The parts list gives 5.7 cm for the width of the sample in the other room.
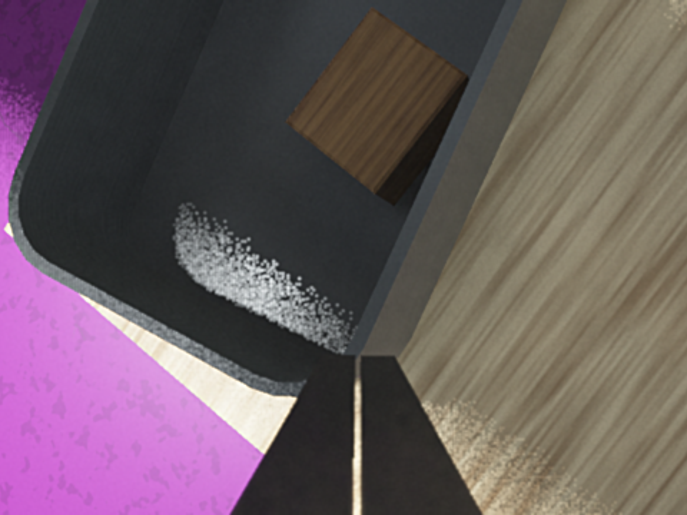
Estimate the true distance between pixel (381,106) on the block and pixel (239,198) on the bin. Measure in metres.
Straight line: 0.061m.
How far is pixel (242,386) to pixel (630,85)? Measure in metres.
Estimated: 0.145m.
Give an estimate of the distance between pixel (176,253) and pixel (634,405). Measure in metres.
About 0.144m apart.
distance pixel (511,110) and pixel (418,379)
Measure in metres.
Approximately 0.082m.
